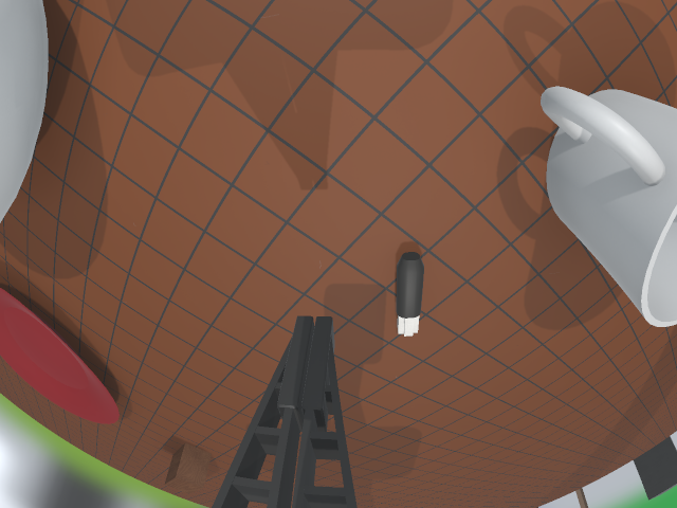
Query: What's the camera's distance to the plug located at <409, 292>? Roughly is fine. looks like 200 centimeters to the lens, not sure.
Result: 17 centimeters
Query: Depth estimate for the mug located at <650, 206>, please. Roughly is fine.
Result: 7 centimeters
